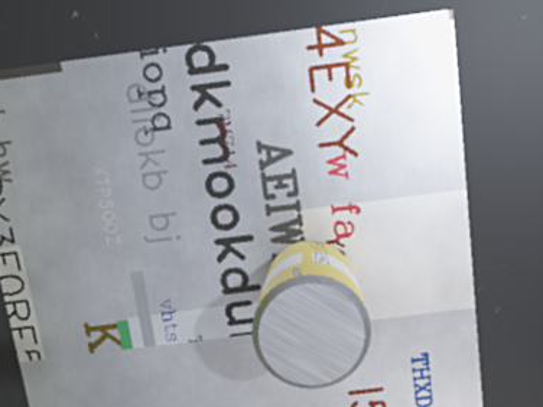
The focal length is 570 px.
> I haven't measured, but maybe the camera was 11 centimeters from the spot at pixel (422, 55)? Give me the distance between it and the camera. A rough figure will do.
about 41 centimeters
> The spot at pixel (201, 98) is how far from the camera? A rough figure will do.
about 42 centimeters
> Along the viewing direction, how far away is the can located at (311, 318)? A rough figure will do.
about 30 centimeters
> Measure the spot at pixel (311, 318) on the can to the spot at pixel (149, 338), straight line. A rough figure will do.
about 18 centimeters
